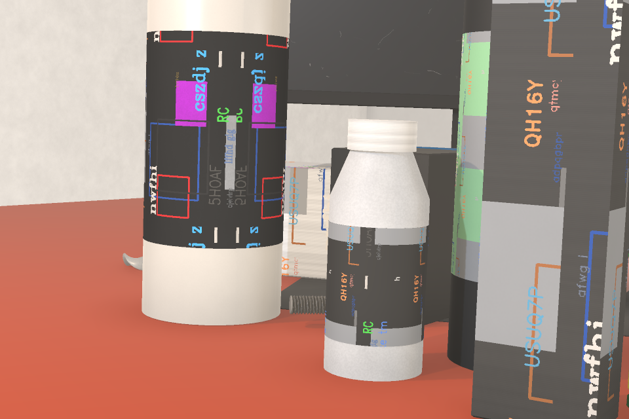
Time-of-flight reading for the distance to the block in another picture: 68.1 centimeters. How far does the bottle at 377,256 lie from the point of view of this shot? Around 43.7 centimeters.
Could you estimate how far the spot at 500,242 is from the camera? Approximately 38.5 centimeters.
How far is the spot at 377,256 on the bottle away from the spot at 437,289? About 13.6 centimeters, straight-line.
